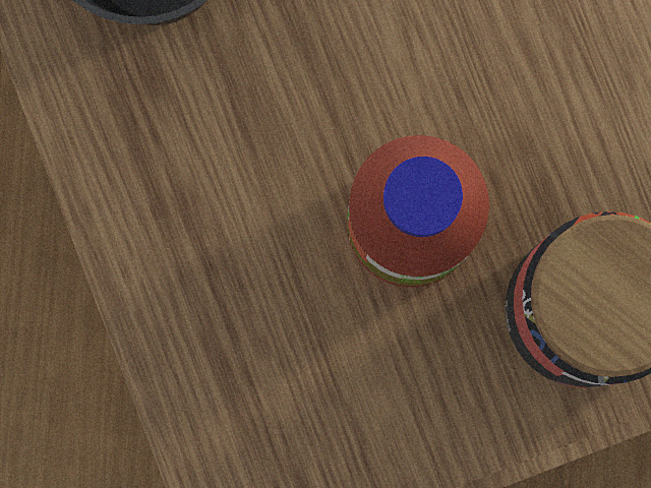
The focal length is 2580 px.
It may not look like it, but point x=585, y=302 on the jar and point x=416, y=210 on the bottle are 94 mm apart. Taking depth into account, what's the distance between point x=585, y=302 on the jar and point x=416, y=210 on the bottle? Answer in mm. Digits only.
94

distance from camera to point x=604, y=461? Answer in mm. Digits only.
1755

